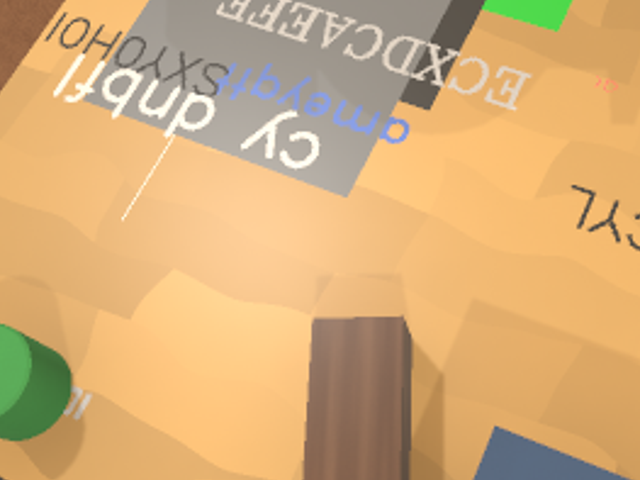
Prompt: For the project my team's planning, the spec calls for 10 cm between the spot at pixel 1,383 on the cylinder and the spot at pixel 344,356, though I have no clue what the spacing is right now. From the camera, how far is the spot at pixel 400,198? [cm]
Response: About 29.5 cm from the camera.

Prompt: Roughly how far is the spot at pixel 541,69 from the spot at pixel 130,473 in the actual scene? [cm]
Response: approx 20.8 cm

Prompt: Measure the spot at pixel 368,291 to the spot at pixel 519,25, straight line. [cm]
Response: roughly 12.4 cm

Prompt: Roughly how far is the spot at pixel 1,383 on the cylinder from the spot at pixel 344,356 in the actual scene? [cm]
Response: 10.9 cm

